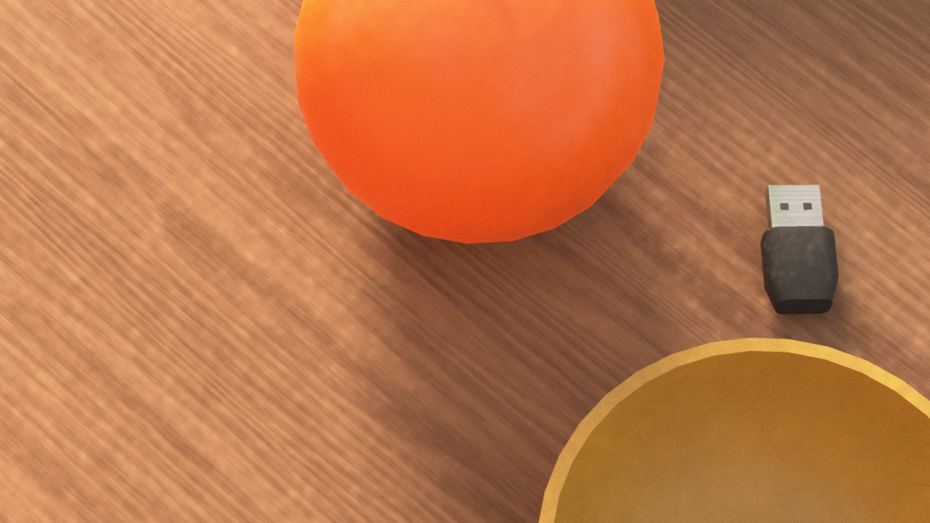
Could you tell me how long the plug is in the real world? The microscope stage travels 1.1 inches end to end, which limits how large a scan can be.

around 1.2 inches

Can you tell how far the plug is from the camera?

around 20.2 inches

